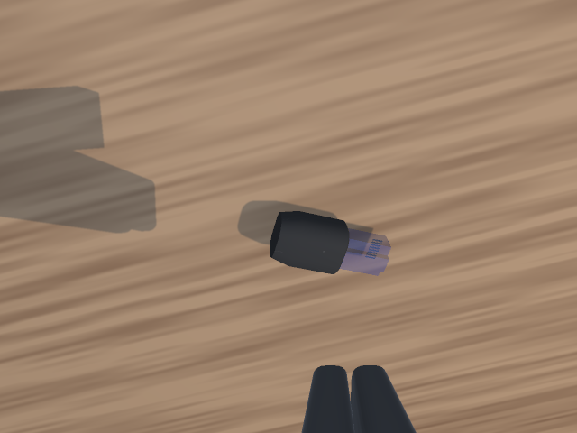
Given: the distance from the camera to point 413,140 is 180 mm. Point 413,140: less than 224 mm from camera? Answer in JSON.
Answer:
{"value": true}
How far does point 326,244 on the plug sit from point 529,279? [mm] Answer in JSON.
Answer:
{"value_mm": 110}
